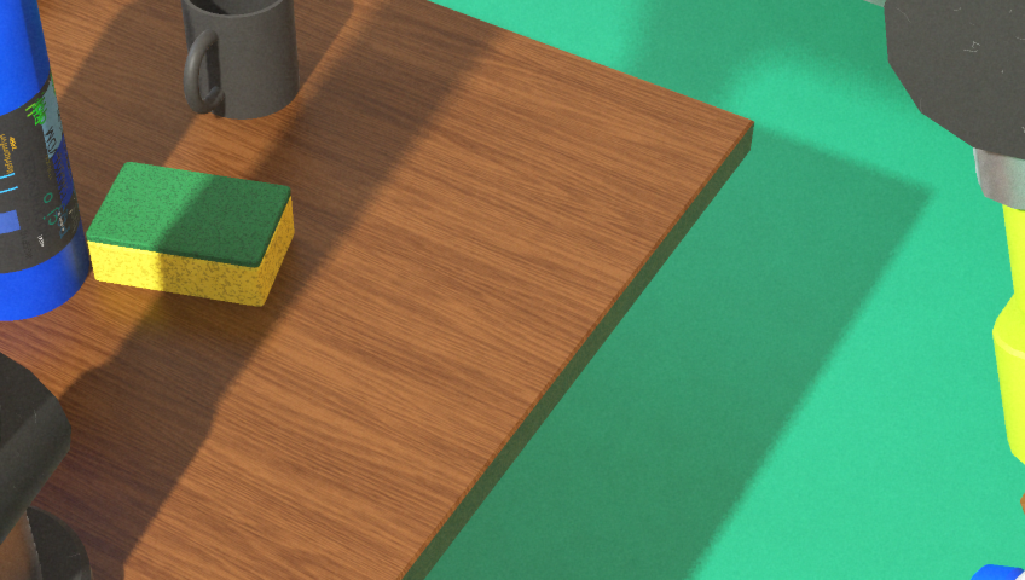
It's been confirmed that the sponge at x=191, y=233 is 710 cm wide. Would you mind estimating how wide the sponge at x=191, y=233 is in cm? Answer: Roughly 7.8 cm. The 710 cm figure must have the wrong number or unit.
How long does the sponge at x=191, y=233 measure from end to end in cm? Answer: 11.8 cm end to end.
